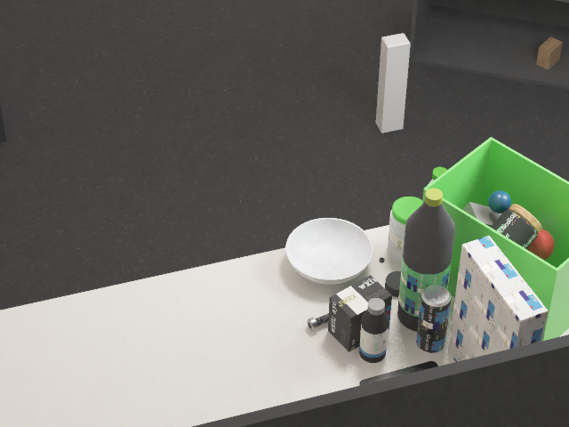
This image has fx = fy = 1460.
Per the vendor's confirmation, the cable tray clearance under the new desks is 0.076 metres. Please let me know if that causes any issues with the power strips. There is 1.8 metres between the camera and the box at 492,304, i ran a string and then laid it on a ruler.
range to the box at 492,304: 1.8 metres
